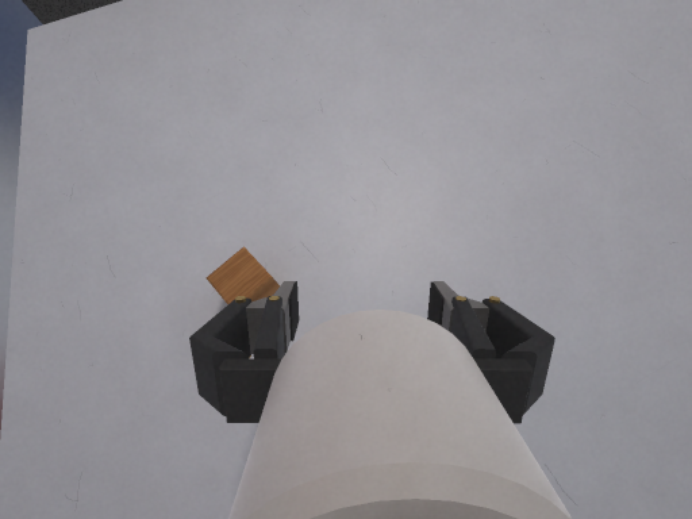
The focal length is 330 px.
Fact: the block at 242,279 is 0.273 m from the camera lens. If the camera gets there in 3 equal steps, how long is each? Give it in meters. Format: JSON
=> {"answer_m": 0.091}
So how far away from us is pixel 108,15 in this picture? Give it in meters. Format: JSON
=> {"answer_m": 0.517}
